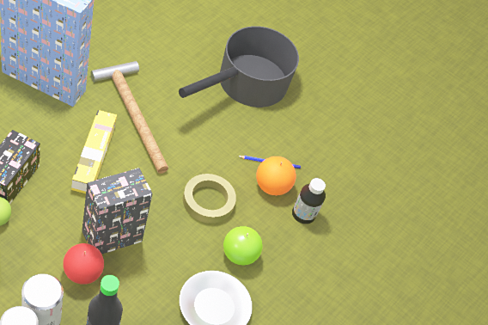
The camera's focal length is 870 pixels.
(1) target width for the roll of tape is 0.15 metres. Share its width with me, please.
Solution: 0.11 metres or so.
